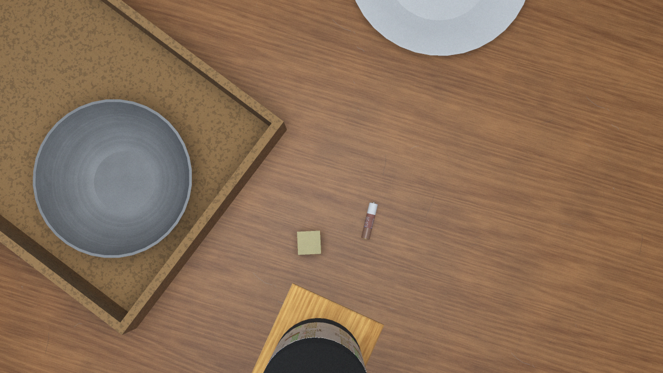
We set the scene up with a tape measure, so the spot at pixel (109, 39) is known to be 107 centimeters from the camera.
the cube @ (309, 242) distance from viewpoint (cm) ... 103
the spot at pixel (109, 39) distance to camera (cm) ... 107
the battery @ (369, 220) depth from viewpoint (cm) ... 105
